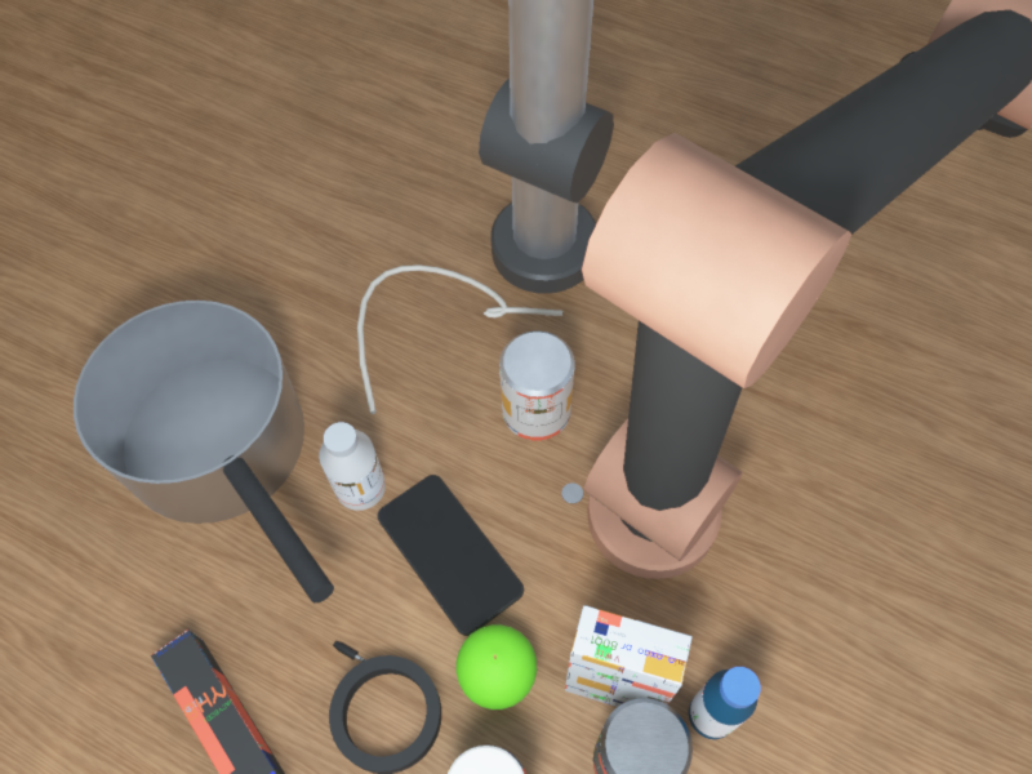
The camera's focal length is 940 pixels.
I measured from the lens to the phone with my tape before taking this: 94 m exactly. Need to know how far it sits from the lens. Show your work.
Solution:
94 m can't be right, so I'll go by the picture.
Real size ≈ 7.6 cm
Edges: (419, 576), (482, 530)
Size in the image = √((482 − 419)² + (576 − 530)²) = 78 px
Depth = focal length × real size / size in the image = 940 × 7.6 / 78 = 91.6 cm
